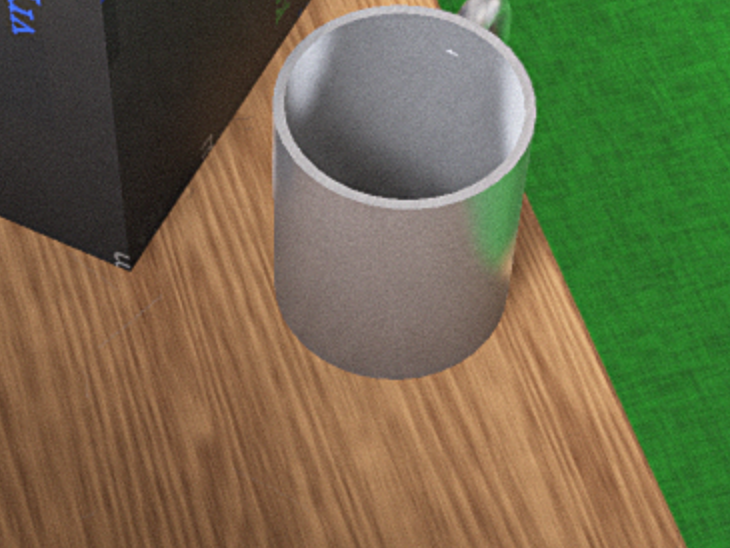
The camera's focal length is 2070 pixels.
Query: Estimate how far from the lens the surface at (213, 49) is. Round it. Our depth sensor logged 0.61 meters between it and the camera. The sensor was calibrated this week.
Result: 0.61 meters.
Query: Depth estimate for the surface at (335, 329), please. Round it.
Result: About 0.59 meters.
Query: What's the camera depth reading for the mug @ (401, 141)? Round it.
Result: About 0.62 meters.
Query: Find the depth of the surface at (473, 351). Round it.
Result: About 0.6 meters.
